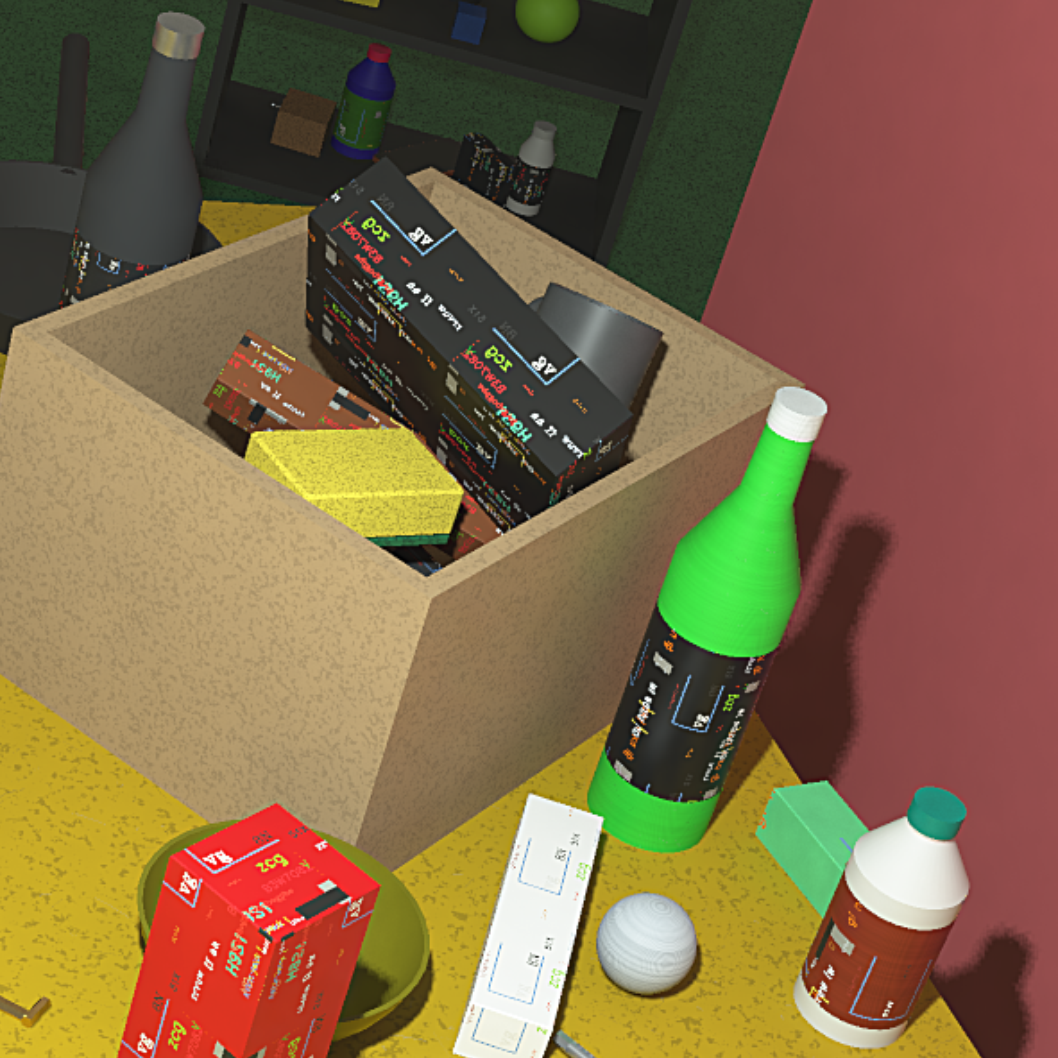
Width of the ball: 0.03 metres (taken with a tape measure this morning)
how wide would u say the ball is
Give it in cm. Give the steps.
True size = 3.0 cm, as given
There's nothing to calculate: the width is 3.0 cm.
